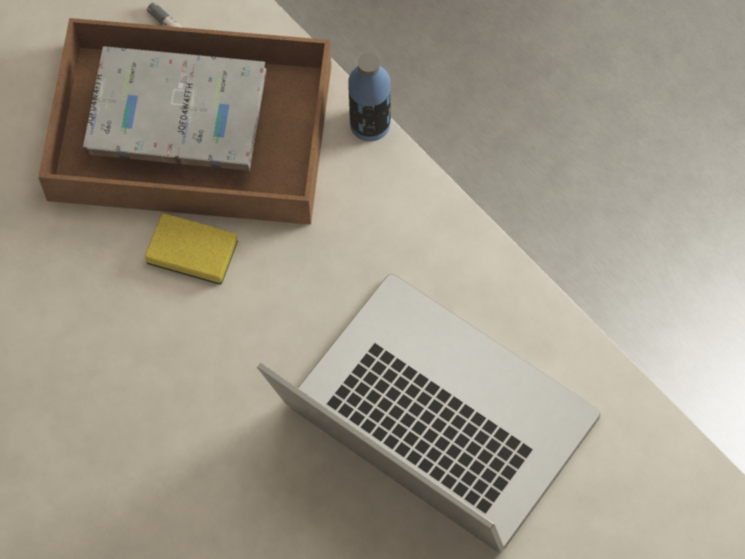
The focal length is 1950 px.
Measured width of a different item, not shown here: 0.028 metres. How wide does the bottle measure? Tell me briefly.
Somewhere near 0.06 metres.

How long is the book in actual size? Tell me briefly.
Estimated 0.24 metres.

